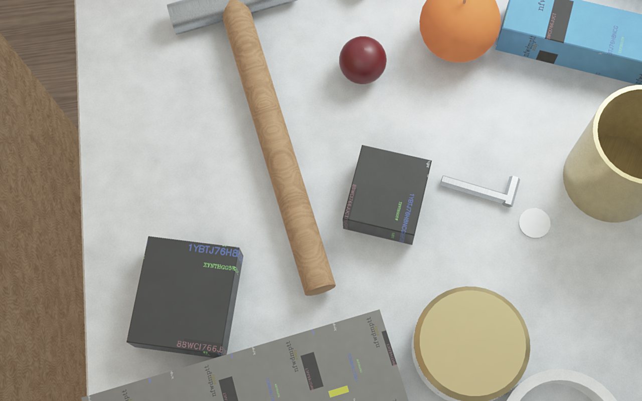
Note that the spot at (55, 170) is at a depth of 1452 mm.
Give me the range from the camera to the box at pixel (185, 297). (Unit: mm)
651 mm
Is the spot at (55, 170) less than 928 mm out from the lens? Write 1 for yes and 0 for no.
0
